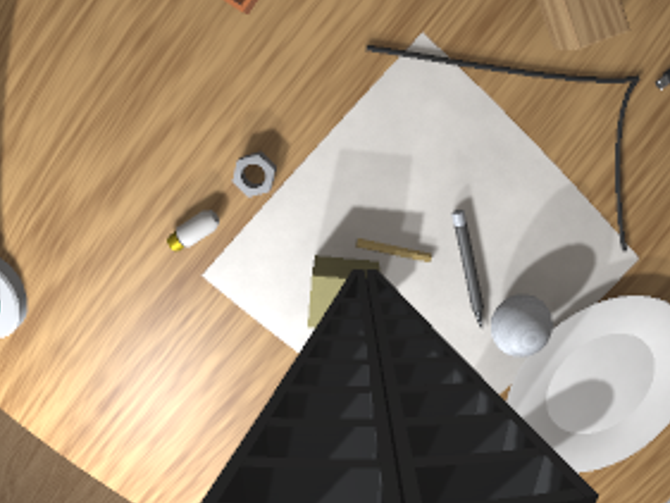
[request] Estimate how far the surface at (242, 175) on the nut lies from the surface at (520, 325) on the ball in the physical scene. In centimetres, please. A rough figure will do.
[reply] Close to 27 cm.
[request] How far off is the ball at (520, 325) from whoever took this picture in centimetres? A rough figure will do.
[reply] The ball at (520, 325) sits about 45 cm away.
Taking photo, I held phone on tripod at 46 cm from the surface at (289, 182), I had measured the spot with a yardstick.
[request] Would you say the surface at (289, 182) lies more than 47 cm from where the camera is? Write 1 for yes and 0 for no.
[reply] 0
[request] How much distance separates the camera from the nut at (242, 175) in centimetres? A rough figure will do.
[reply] Depth: 45 cm.
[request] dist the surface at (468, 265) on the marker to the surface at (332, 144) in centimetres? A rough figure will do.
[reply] Straight line: 16 cm.
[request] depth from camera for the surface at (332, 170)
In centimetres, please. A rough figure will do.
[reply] Depth: 46 cm.
